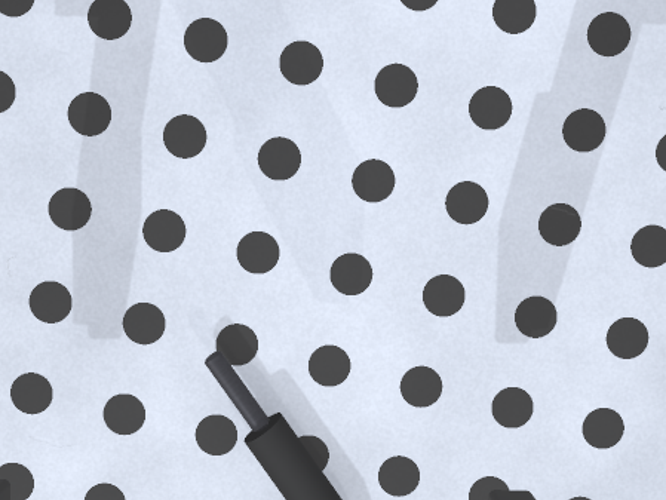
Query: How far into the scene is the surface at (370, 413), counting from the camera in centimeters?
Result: About 13.2 cm.
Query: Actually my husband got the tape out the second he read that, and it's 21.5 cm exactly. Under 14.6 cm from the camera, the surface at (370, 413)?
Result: No.
